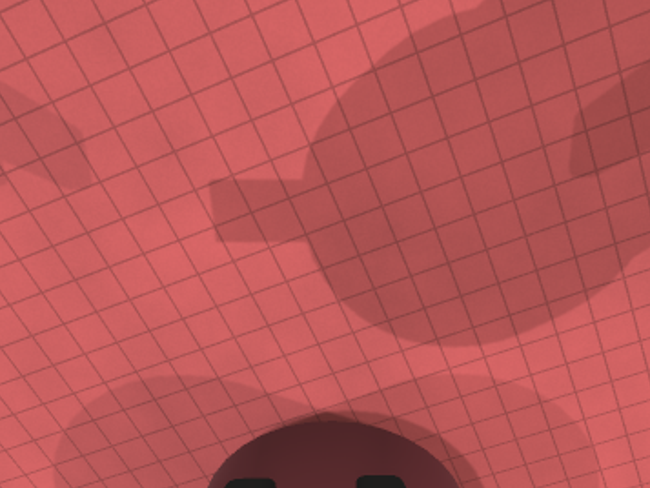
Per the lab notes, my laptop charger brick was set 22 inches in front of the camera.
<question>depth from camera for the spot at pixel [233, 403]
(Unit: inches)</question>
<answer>8.1</answer>
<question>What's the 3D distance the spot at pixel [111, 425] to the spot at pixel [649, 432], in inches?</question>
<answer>7.2</answer>
